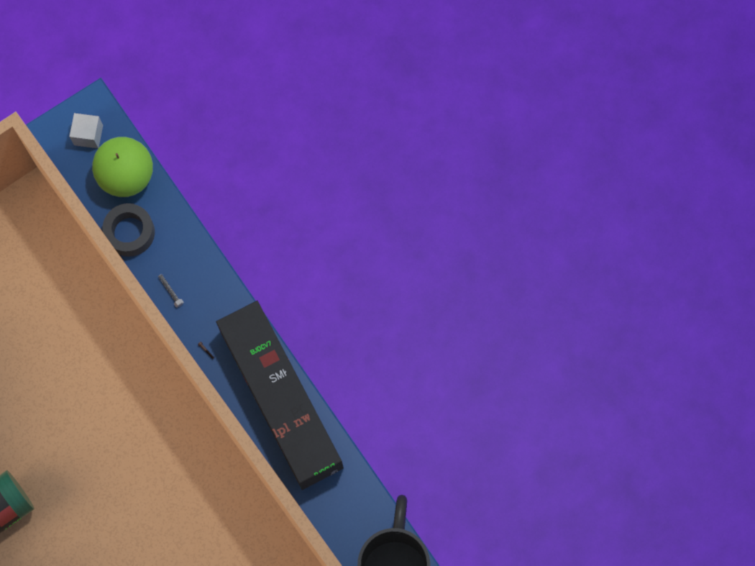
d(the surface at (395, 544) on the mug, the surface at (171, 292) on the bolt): 1.1 feet
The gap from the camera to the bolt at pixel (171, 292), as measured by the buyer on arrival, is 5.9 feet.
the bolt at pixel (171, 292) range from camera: 5.9 feet
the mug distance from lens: 5.7 feet
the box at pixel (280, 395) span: 0.6 feet
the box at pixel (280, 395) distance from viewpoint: 5.7 feet
